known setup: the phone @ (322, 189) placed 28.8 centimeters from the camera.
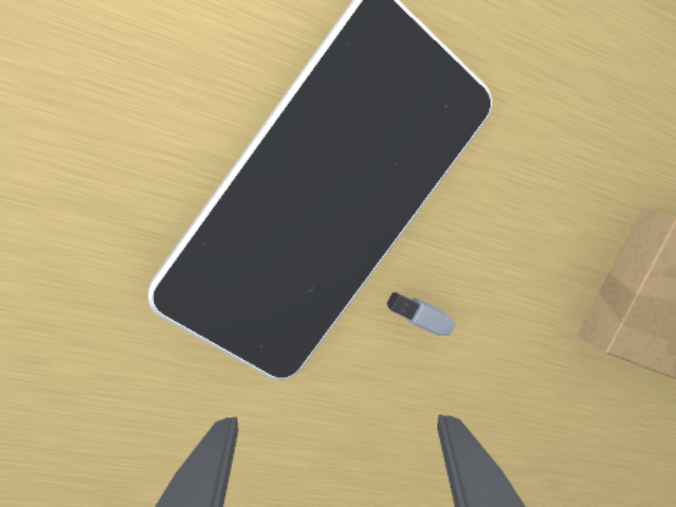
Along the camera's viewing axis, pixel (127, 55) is 25.5 centimeters out.
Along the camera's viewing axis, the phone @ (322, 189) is 28.8 centimeters out.
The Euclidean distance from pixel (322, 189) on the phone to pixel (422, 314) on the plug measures 9.3 centimeters.
